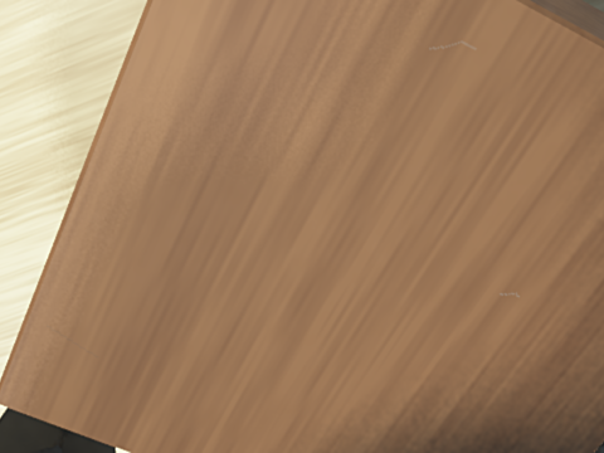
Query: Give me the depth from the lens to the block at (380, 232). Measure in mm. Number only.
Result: 69
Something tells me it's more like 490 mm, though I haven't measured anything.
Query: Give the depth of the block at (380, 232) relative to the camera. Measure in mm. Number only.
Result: 69
